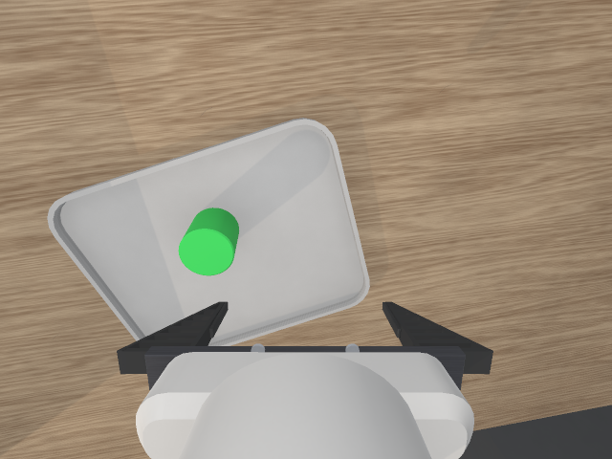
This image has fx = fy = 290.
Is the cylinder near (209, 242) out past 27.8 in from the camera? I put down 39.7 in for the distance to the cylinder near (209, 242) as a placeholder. No
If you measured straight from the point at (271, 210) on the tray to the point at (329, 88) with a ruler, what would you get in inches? 3.8 in
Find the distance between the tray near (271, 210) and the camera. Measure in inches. 9 in
